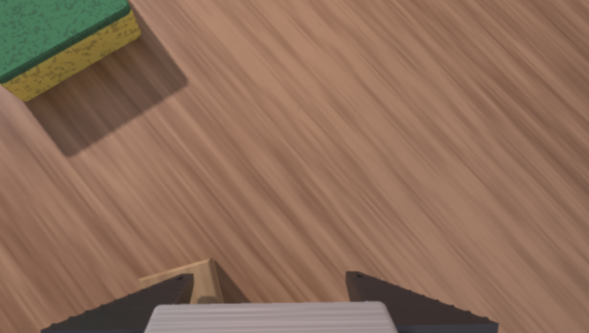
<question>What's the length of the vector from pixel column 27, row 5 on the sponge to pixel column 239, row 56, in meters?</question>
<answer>Approx. 0.108 metres</answer>
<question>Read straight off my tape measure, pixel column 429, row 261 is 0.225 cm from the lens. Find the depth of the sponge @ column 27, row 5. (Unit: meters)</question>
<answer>Approx. 0.191 metres</answer>
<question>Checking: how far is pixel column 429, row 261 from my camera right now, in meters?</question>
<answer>That 0.225 cm doesn't fit this picture. I'd estimate 0.225 metres.</answer>
